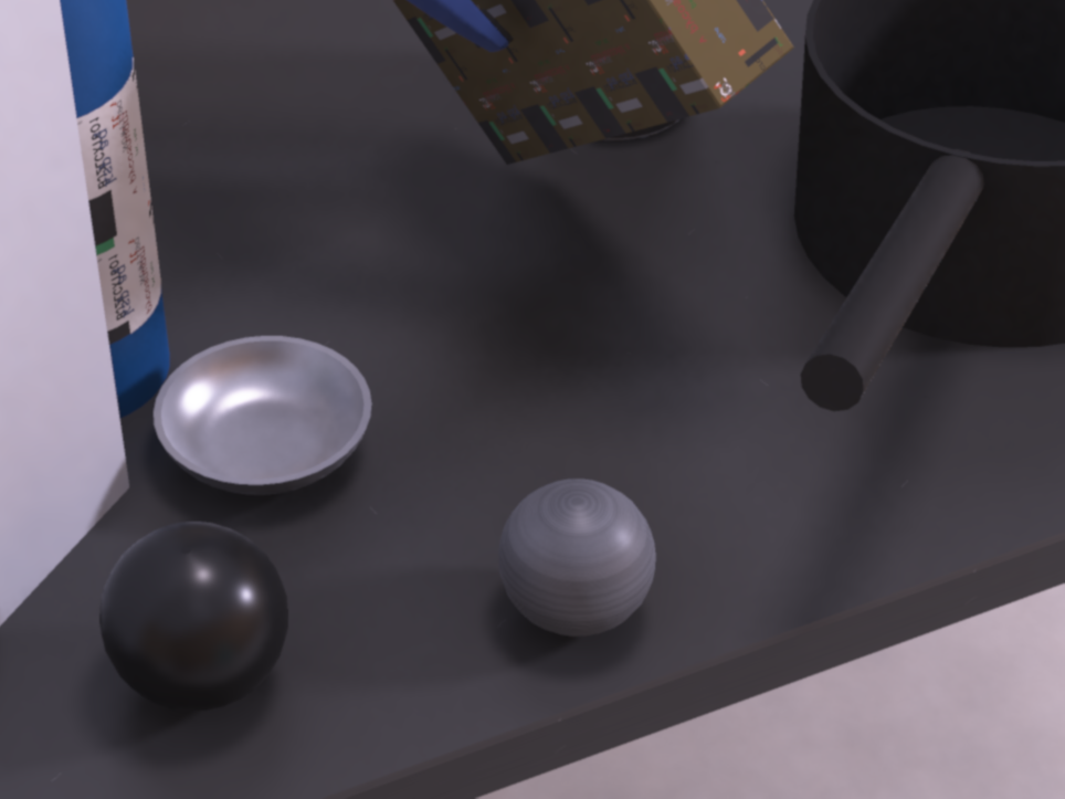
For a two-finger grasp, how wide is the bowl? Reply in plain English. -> Around 8.5cm, I'd say.
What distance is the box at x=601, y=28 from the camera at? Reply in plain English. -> Roughly 91.6cm from the viewpoint.
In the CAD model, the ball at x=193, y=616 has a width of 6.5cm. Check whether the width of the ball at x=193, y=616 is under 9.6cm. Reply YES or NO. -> YES
